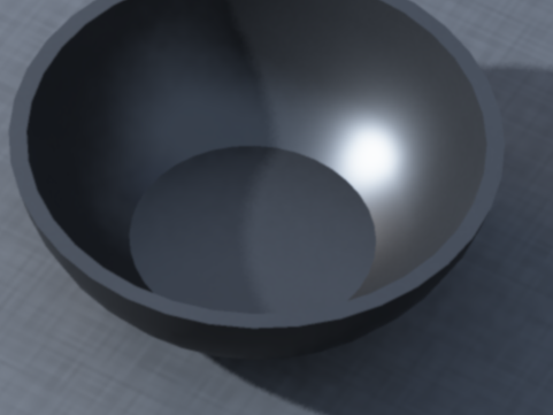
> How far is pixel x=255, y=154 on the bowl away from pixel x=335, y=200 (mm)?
My estimate is 17mm.
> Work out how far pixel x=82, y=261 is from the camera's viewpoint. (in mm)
I'd say 920mm.
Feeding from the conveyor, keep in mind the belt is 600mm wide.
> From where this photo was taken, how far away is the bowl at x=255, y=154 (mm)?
Close to 971mm.
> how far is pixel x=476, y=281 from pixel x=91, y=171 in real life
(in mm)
Close to 68mm.
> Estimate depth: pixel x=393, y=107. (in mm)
Approximately 965mm.
